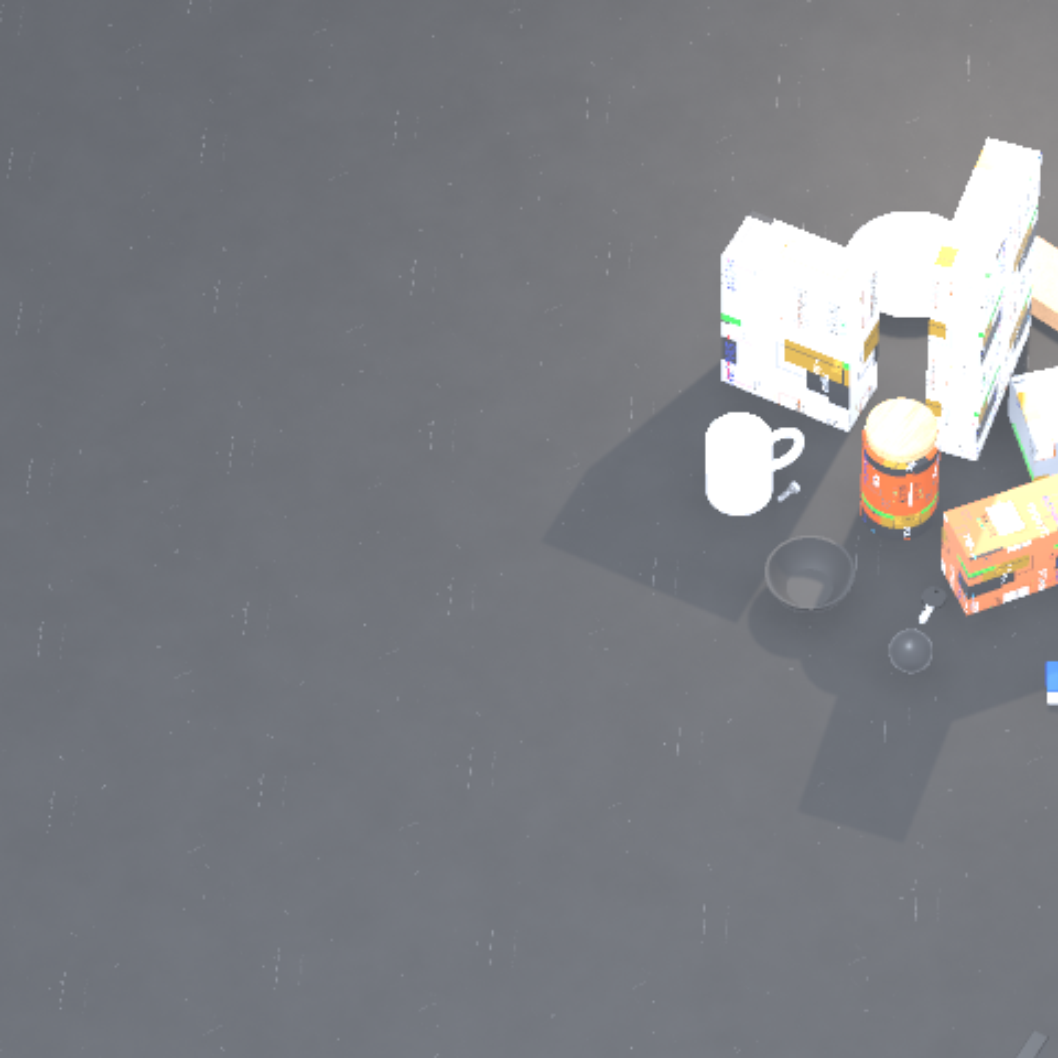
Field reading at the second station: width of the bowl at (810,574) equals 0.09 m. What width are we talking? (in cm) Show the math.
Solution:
Real size = 9.0 cm (as stated)
There's nothing to calculate: the width is 9.0 cm.
